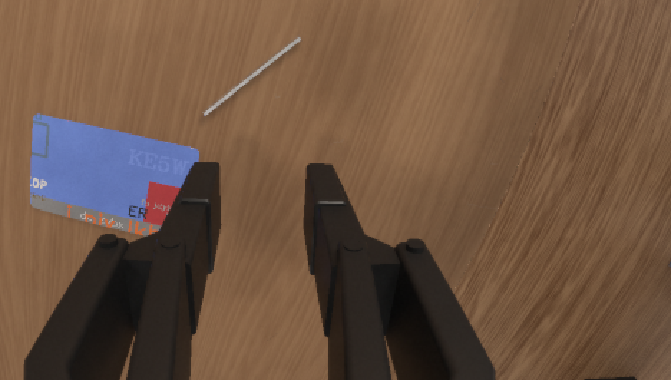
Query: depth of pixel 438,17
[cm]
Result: 20.3 cm
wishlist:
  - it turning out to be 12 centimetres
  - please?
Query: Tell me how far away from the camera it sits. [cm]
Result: 20.3 cm
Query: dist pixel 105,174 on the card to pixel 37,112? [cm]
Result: 4.6 cm
